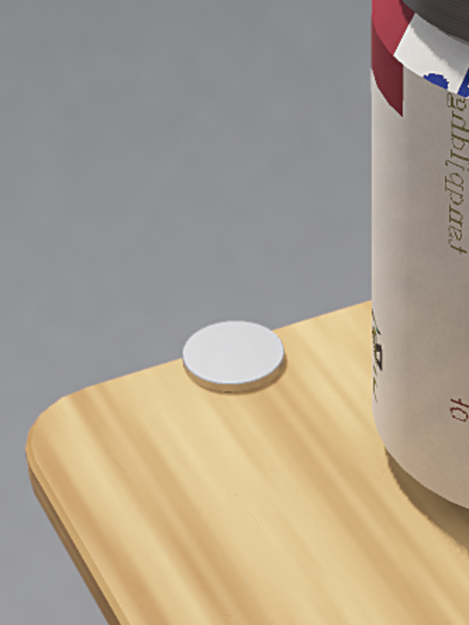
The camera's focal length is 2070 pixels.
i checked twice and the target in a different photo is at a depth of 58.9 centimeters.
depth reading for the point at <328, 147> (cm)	238.1
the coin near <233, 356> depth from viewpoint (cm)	36.6
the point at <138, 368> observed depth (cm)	206.8
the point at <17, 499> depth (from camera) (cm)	191.9
